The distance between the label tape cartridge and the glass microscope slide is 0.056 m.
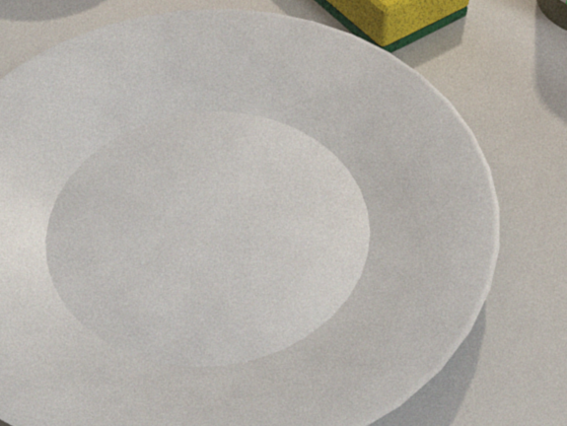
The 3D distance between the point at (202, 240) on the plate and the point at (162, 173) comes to 0.042 m.
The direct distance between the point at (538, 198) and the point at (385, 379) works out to 0.127 m.
